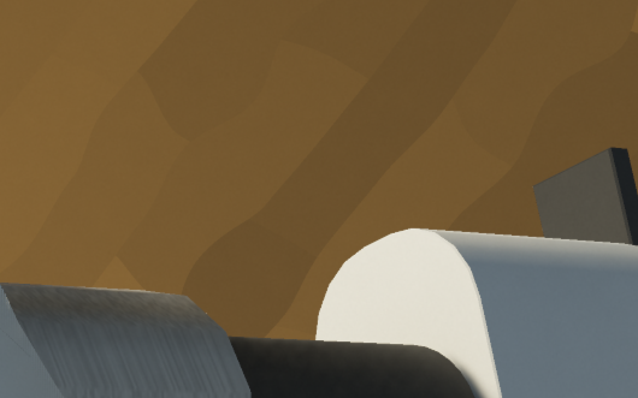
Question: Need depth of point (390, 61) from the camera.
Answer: 219 cm

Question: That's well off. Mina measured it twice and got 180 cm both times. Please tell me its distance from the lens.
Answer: 180 cm

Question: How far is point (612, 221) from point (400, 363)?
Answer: 7 cm

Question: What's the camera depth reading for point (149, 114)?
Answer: 179 cm

